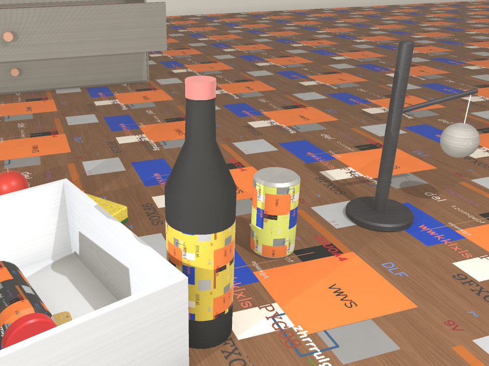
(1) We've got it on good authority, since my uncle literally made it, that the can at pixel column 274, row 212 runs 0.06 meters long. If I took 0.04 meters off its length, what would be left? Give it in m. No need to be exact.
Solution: 0.02 meters
